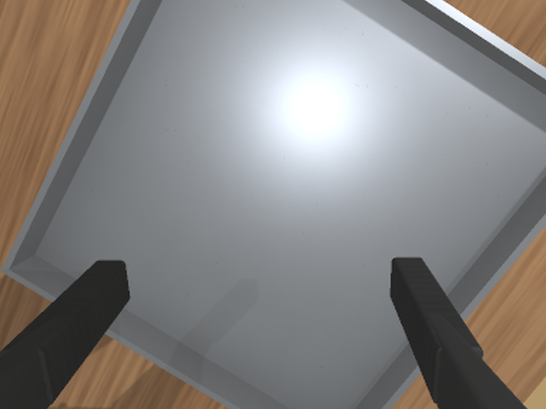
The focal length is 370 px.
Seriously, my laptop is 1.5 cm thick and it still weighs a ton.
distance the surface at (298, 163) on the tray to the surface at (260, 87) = 4.6 cm.
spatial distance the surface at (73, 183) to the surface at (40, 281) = 6 cm.
